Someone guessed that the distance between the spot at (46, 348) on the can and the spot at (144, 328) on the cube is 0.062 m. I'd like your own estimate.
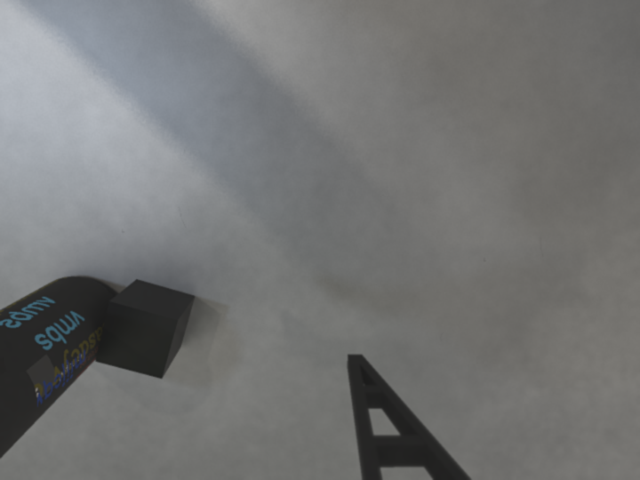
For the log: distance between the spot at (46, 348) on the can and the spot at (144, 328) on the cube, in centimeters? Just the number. 4.7
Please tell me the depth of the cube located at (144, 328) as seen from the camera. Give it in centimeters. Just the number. 22.9
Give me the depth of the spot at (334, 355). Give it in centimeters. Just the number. 27.9
